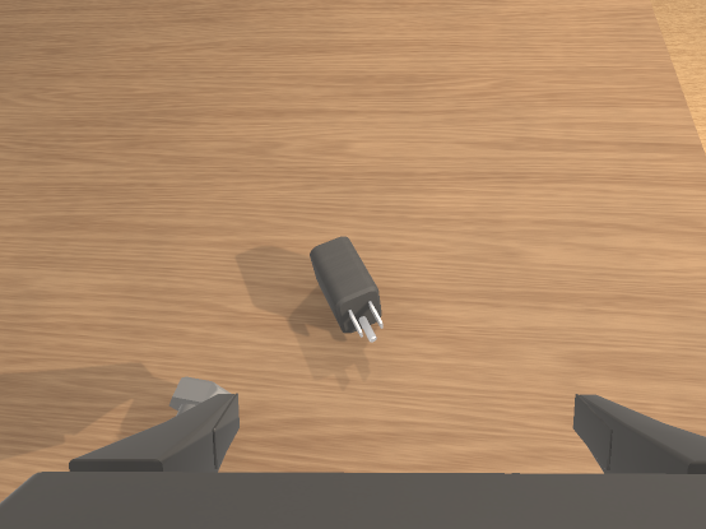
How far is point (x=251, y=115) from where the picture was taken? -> about 483 mm
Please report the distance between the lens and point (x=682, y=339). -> about 298 mm
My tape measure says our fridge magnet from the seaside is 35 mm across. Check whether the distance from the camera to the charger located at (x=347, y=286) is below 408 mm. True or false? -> true
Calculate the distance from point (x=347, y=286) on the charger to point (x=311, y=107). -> about 236 mm
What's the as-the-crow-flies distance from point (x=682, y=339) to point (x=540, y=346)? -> about 79 mm
